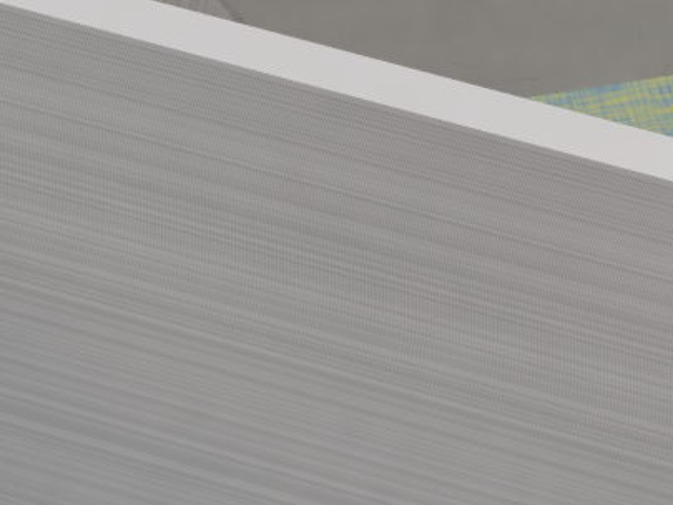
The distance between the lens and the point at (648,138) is 77.9 cm.
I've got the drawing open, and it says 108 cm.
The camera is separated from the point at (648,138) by 108 cm.
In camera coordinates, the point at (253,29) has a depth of 109.9 cm.
